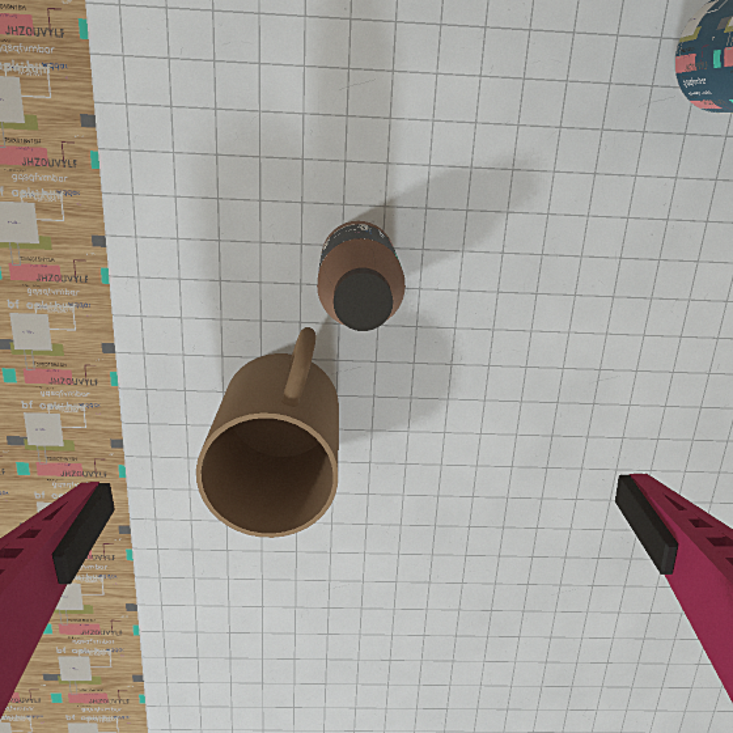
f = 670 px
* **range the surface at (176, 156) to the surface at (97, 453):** 107.7 centimetres.
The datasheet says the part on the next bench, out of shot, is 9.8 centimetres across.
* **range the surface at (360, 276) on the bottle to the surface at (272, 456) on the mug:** 19.9 centimetres.
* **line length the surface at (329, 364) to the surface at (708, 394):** 27.5 centimetres.
